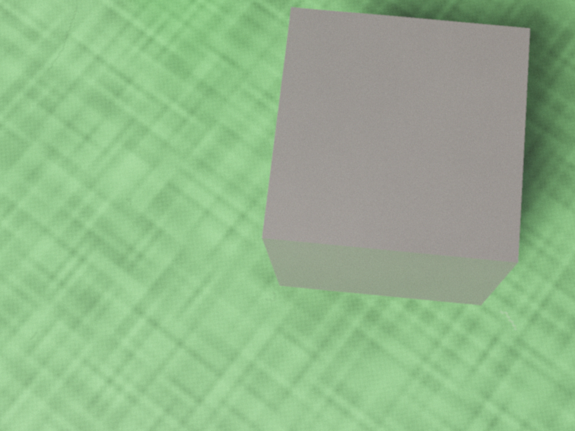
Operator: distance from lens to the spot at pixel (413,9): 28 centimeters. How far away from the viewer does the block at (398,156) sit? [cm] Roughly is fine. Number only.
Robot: 21
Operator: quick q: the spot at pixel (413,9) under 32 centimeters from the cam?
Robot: yes
